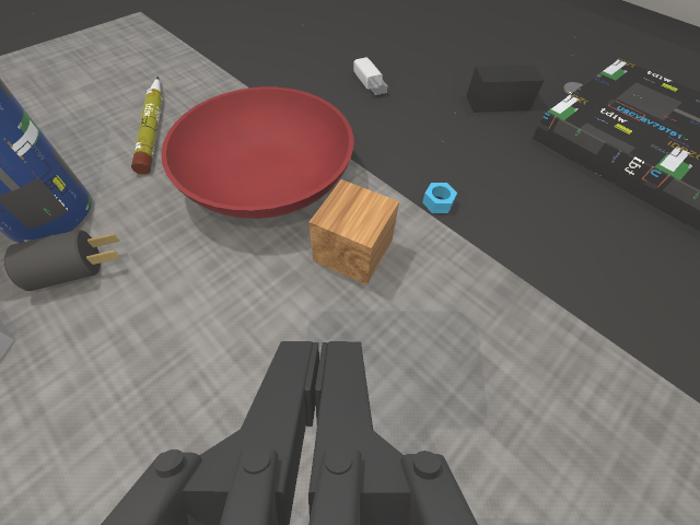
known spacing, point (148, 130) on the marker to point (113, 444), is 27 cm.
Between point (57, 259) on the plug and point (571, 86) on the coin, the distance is 52.5 cm.
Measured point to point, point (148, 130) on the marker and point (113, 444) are 27 cm apart.
